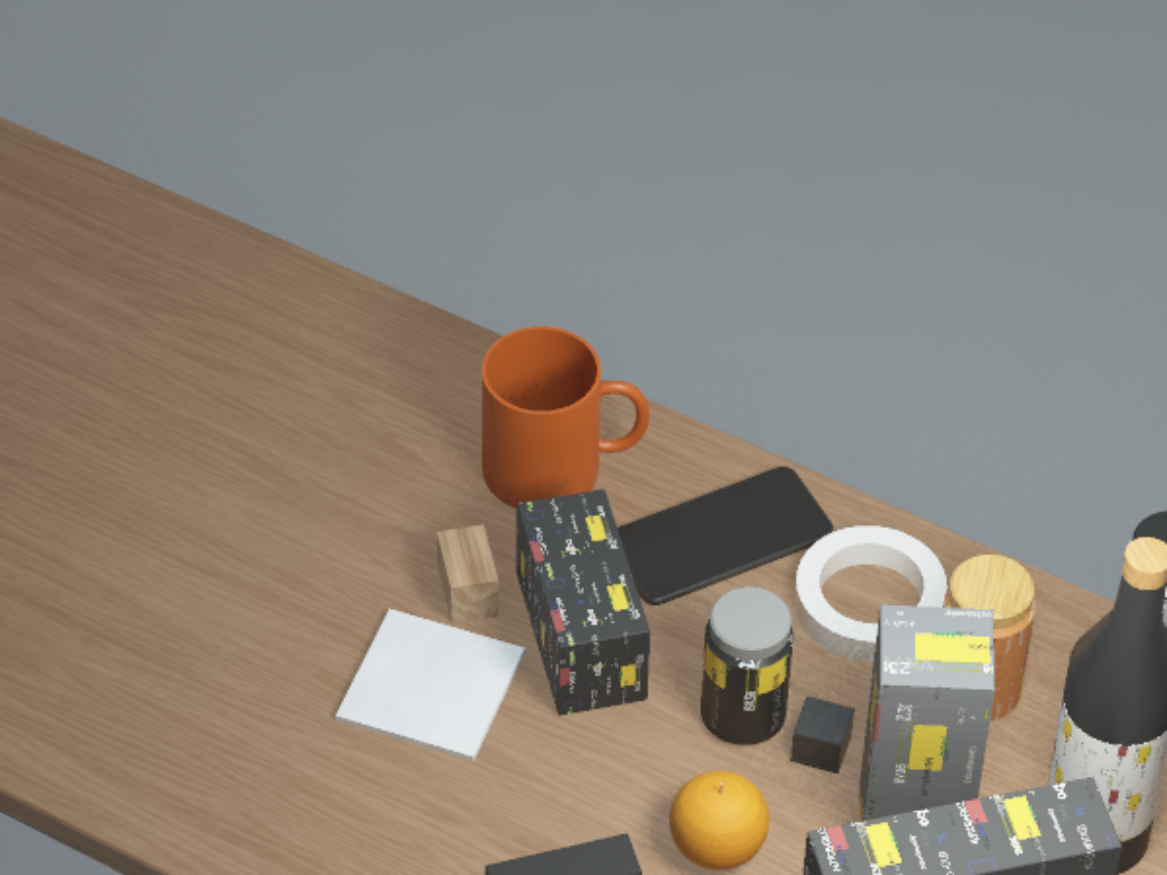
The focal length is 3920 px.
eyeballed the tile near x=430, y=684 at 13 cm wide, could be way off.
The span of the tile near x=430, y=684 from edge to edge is 10 cm.
